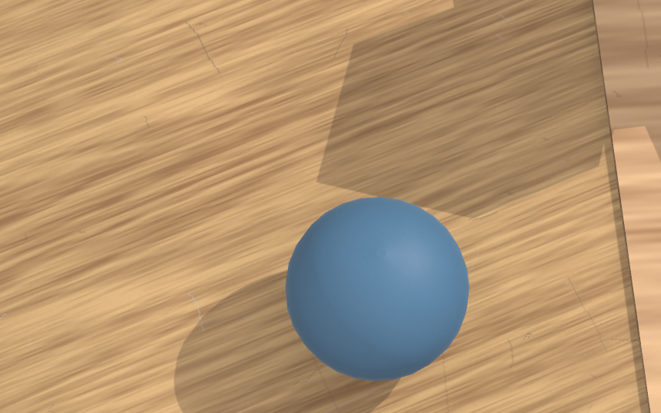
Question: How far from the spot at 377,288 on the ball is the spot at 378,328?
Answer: A string stretched from the spot at 377,288 on the ball to the spot at 378,328 would measure 9 mm.

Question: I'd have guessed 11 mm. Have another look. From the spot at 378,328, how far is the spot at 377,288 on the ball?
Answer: The 3D distance between the spot at 377,288 on the ball and the spot at 378,328 comes to 9 mm.

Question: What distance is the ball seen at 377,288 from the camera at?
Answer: In camera coordinates, the ball seen at 377,288 has a depth of 603 mm.

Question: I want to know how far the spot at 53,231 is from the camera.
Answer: The spot at 53,231 is at a depth of 652 mm.

